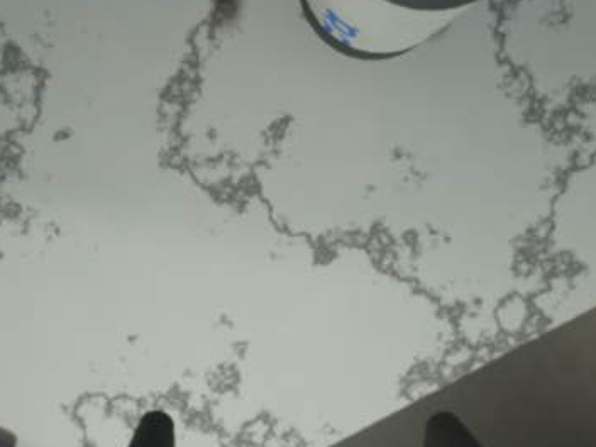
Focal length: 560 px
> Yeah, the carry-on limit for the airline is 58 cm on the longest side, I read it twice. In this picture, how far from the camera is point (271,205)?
19.8 cm
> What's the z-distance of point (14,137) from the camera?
19 cm
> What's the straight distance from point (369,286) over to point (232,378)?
6.1 cm
